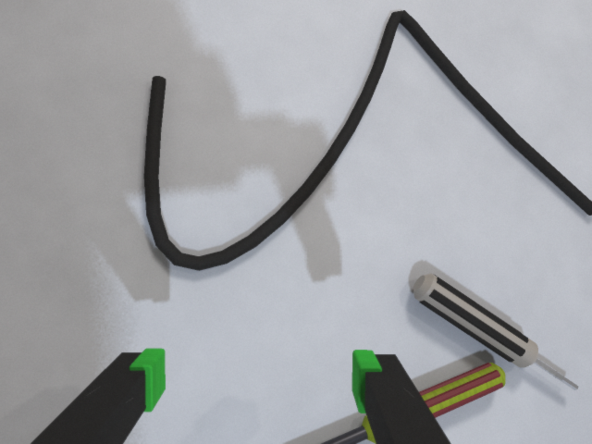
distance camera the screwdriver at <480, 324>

22.3 cm

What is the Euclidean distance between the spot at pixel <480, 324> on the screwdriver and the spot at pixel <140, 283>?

16.4 cm

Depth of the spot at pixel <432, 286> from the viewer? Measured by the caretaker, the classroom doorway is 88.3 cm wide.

22.1 cm

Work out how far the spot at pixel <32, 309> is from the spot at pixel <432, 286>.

18.2 cm

